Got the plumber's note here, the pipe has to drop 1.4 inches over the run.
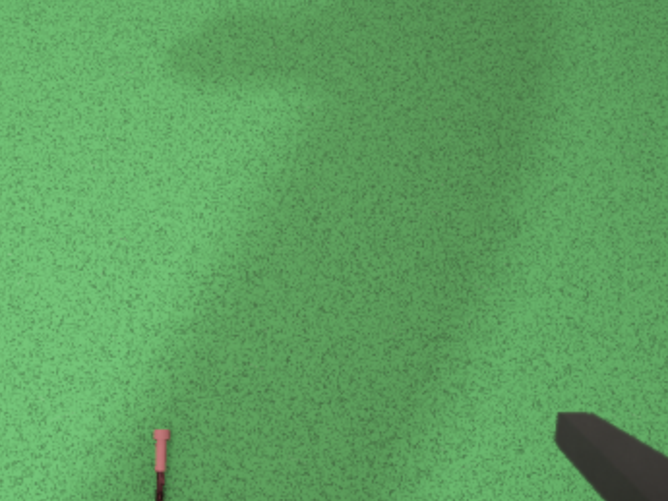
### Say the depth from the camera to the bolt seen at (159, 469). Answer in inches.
Approx. 14.3 inches

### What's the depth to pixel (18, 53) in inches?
Approx. 16.6 inches

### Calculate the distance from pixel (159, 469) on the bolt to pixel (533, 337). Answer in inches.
Approx. 9.8 inches

